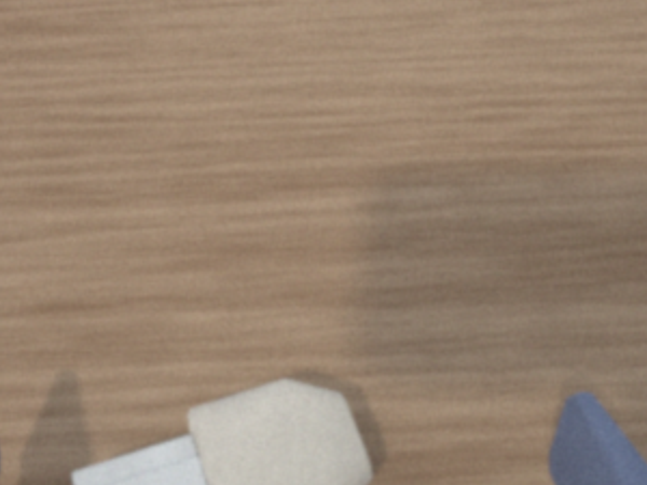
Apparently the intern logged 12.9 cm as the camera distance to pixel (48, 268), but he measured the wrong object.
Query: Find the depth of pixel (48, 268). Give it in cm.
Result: 12 cm.
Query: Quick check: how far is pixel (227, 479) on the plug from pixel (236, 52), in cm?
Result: 7.4 cm.
